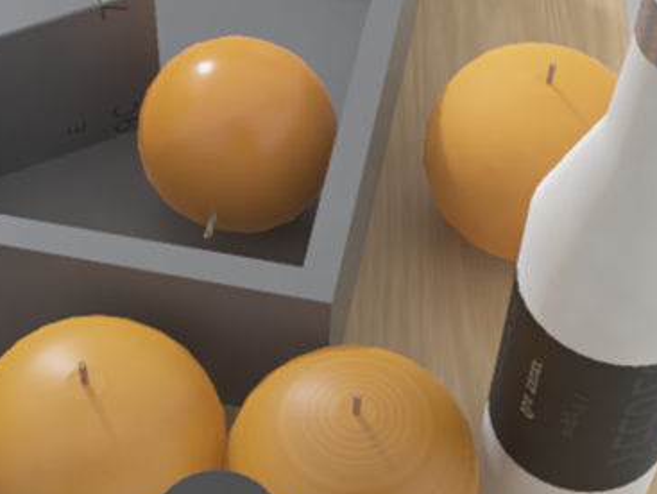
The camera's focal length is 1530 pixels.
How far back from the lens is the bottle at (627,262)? 0.4 m
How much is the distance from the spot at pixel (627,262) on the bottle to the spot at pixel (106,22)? 0.247 m
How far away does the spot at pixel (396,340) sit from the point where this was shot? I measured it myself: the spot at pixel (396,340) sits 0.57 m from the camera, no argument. 0.57 m
